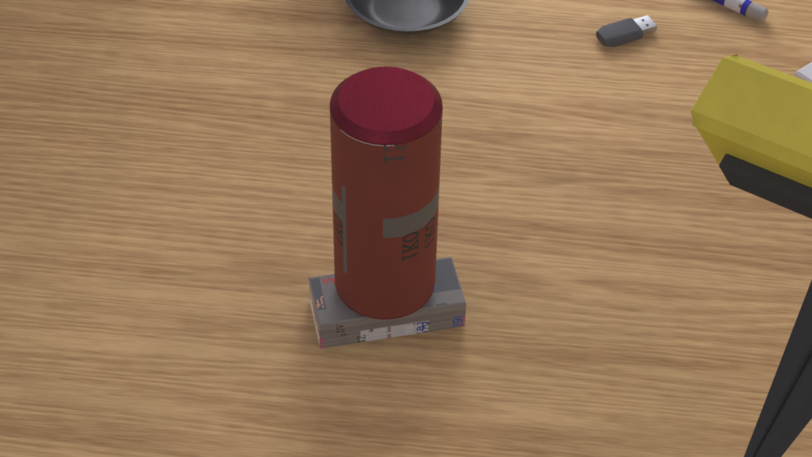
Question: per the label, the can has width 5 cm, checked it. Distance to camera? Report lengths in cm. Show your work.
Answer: Real size = 5.0 cm (from the question)
Endpoints: (332, 193), (438, 193)
Size in pixels = 438 - 332 = 106 px
Focal length ≈ 1580 px
Depth = focal length · real size / size in pixels = 1580 · 5.0 / 106 = 74.5 cm
